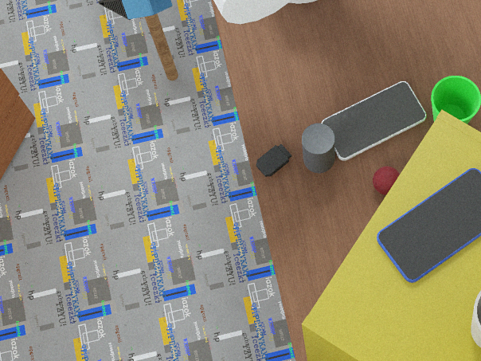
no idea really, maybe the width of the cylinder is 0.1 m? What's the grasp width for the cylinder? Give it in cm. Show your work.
Depth ~ 140.7 cm
Edges: (303, 148), (334, 148)
Size in the image = 334 - 303 = 31 px
Focal length ~ 1050 px
Real size = depth * size in the image / focal length = 140.7 * 31 / 1050 = 4.2 cm
